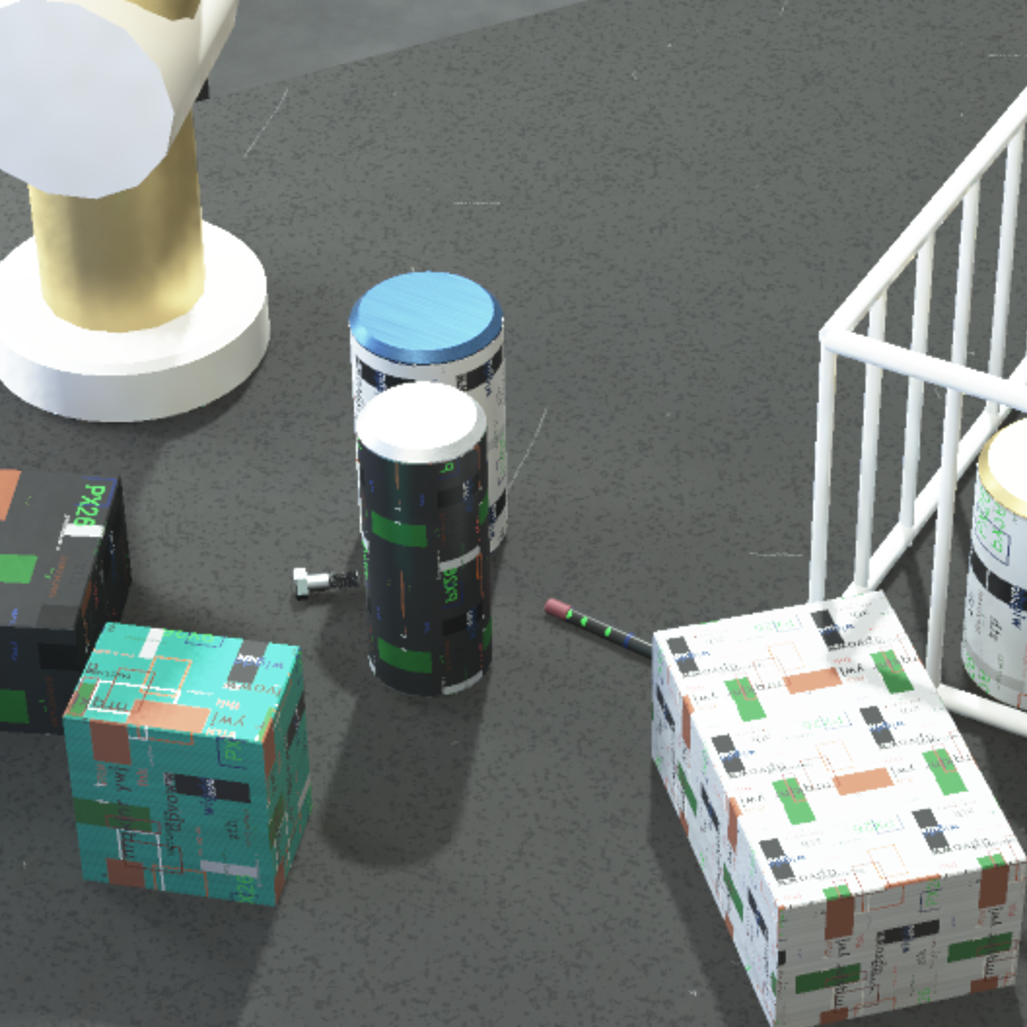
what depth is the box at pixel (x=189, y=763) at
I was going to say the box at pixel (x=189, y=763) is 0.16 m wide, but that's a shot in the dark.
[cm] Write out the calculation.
True size ≈ 10.2 cm
Edge pixels: (67, 748), (308, 779)
Apparent size = √((308 - 67)² + (779 - 748)²) = 243 px
Focal length ≈ 3610 px
Depth = focal length · true size / apparent size = 3610 · 10.2 / 243 = 151.5 cm
